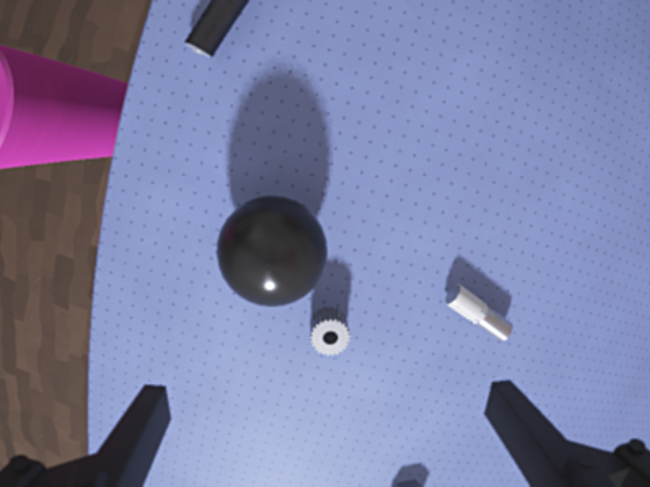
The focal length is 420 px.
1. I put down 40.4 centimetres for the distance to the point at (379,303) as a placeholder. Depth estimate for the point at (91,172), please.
Seen from the camera, the point at (91,172) lies at a depth of 83.3 centimetres.
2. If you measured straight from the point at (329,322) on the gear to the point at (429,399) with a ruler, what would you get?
A string stretched from the point at (329,322) on the gear to the point at (429,399) would measure 10.4 centimetres.
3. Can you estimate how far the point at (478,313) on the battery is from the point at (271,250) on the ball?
A string stretched from the point at (271,250) on the ball to the point at (478,313) on the battery would measure 13.7 centimetres.
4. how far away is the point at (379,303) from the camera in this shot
The point at (379,303) has a depth from the camera of 25.2 centimetres.
